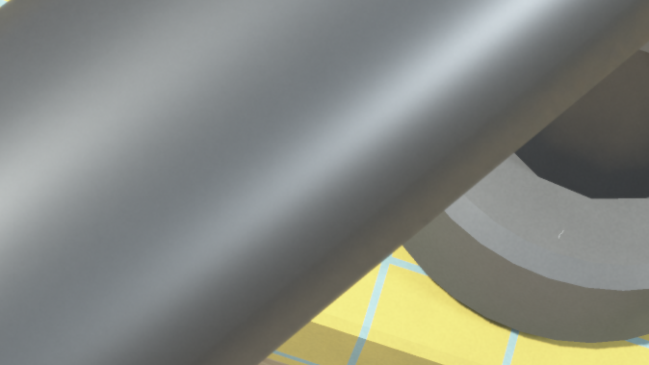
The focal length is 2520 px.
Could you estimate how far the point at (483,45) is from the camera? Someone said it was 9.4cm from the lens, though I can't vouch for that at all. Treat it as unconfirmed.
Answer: roughly 30.1cm
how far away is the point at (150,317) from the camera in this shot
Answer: roughly 28.5cm
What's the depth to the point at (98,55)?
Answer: roughly 28.9cm
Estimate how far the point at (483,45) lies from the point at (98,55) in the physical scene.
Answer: roughly 4.7cm
